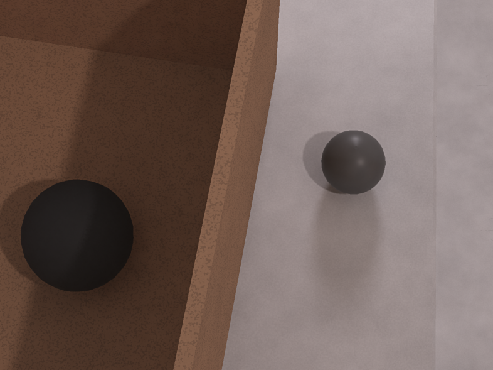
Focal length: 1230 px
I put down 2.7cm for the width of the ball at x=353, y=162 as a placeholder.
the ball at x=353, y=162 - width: 3.4cm.
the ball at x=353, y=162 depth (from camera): 64.2cm.
